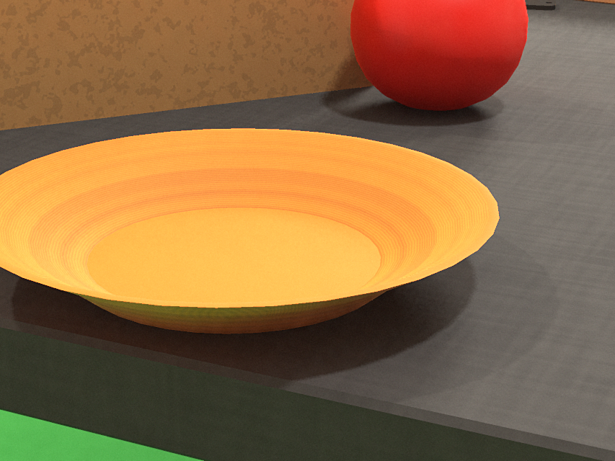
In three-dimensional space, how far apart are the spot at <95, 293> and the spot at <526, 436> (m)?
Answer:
About 0.112 m, straight-line.
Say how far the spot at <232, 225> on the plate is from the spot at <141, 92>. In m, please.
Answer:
It's about 0.16 m.
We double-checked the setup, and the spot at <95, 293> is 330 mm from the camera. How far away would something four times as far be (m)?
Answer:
That would be 1.32 m.
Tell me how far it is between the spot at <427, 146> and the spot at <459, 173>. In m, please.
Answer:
I get 0.106 m.
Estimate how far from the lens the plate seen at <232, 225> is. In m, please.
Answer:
It's 0.429 m away.
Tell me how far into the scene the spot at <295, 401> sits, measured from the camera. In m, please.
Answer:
The depth is 0.333 m.
